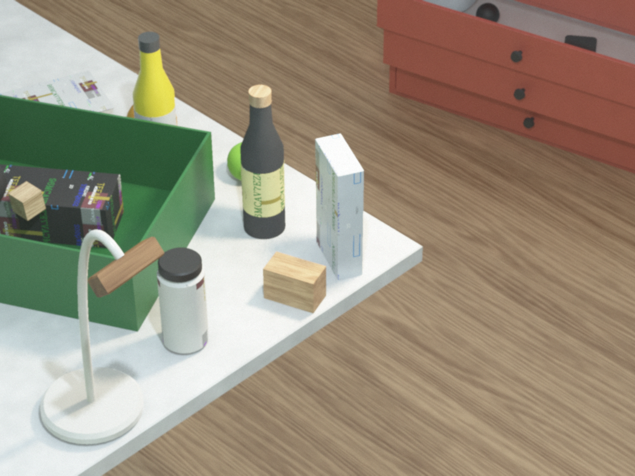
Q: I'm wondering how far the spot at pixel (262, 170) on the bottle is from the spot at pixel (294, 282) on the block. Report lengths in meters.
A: approx. 0.17 m
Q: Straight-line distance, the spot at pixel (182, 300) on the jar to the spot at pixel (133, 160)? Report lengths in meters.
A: approx. 0.38 m
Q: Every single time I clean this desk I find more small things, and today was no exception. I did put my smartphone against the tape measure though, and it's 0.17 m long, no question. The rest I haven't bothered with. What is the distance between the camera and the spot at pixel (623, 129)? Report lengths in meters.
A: approx. 3.83 m
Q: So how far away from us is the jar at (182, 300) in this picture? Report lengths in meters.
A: approx. 2.1 m
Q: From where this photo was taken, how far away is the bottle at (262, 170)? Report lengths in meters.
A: approx. 2.27 m
